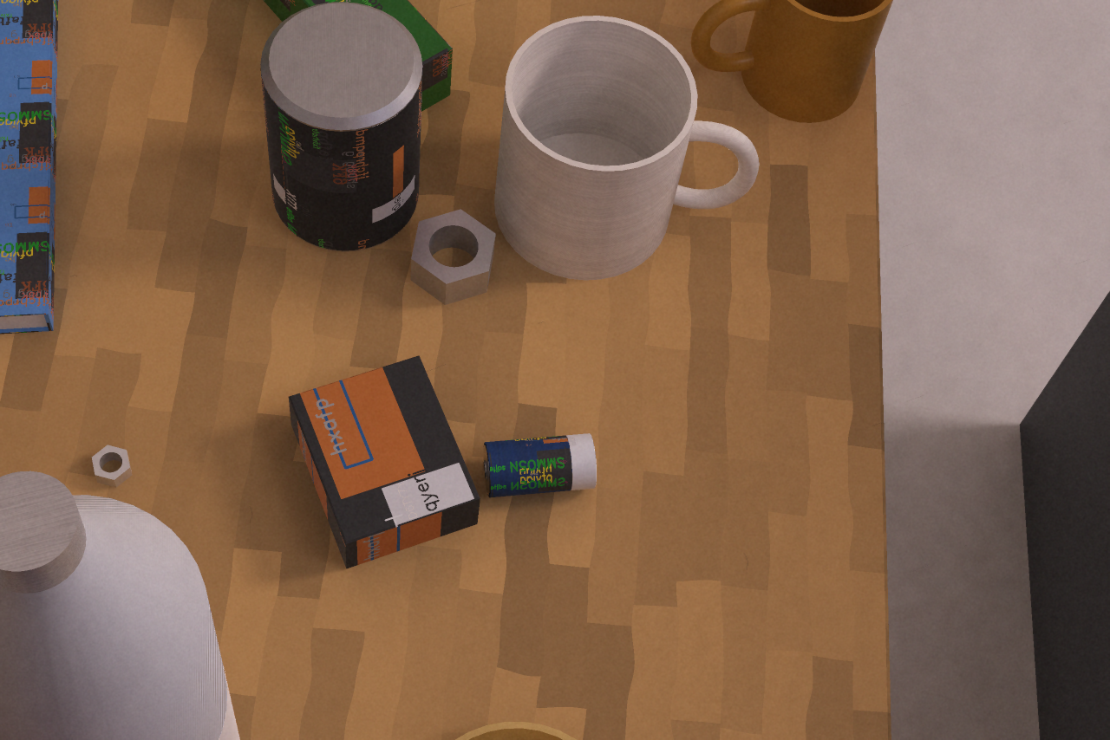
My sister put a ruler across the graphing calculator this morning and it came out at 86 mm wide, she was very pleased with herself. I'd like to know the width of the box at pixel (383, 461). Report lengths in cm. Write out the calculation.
Depth ≈ 82.9 cm
Edges: (314, 486), (452, 433)
Span in the image = √((452 − 314)² + (486 − 433)²) = 148 px
Focal length ≈ 1820 px
Physical span = depth × span in the image ÷ focal length = 82.9 × 148 ÷ 1820 = 6.7 cm
